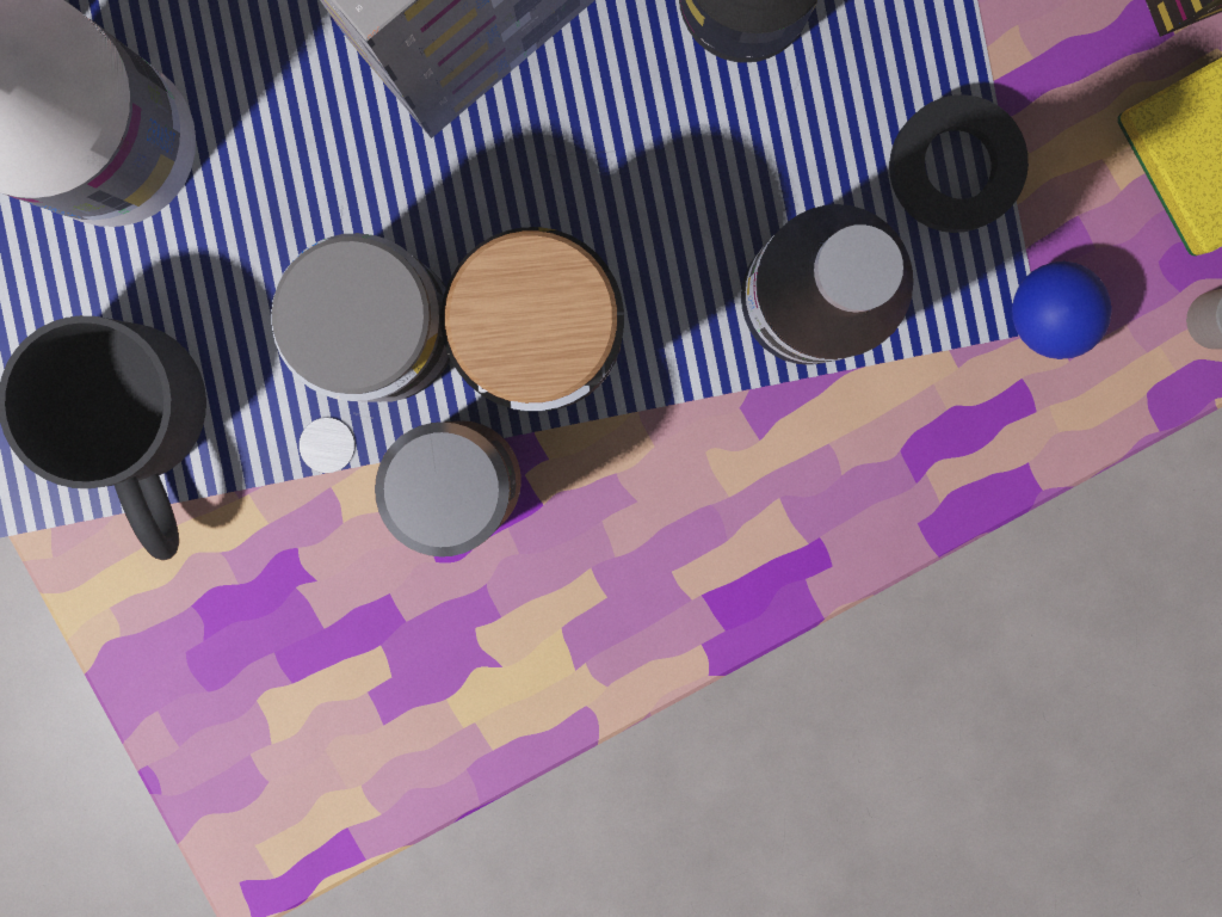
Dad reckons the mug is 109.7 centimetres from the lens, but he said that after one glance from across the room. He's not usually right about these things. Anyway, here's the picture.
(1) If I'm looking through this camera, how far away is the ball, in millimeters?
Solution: 1056 mm
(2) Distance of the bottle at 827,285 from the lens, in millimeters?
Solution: 868 mm
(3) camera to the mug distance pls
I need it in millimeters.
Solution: 1096 mm
